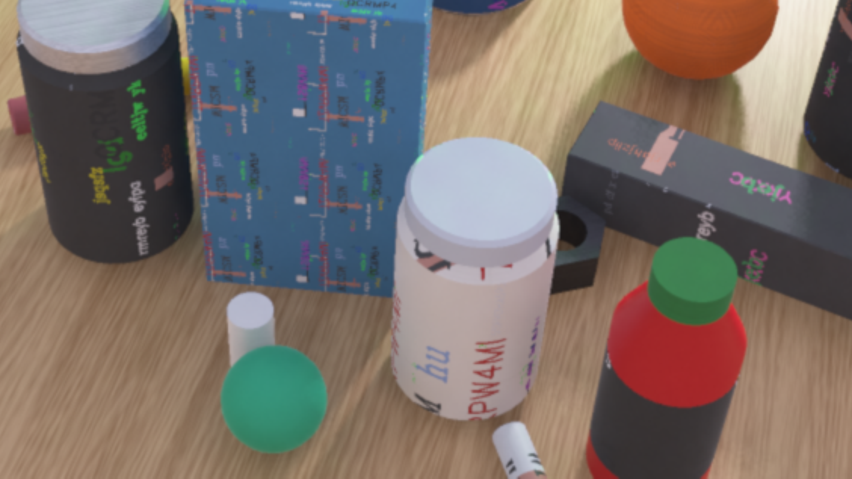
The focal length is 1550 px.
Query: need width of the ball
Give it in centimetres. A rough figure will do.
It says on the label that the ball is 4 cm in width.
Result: 4 cm
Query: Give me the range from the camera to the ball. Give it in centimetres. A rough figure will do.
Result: Approximately 59 cm
